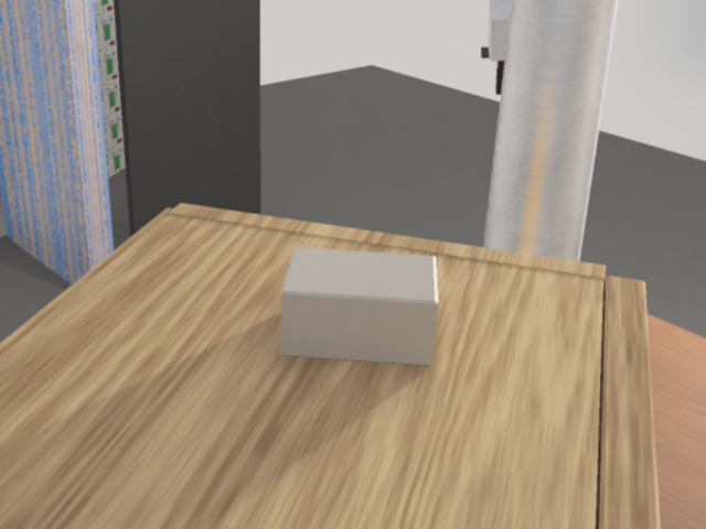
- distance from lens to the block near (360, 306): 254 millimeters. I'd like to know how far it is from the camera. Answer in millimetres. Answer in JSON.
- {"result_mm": 254}
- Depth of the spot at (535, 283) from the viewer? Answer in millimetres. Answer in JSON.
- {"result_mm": 314}
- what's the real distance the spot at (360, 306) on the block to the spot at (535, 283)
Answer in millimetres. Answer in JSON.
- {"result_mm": 86}
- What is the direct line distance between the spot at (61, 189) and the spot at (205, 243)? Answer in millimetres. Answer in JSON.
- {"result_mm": 2936}
